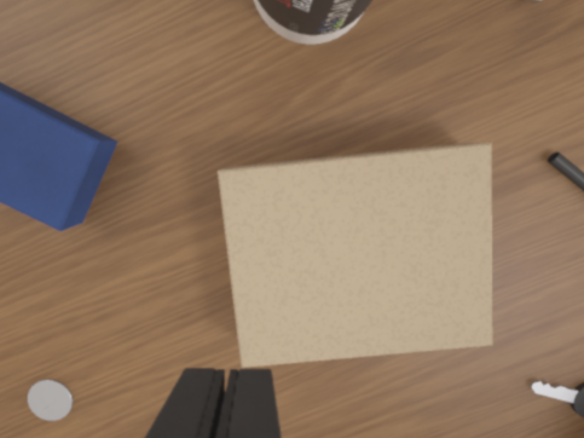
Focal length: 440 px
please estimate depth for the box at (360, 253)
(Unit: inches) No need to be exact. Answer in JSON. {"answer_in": 7}
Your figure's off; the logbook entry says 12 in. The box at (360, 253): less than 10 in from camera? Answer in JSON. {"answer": false}
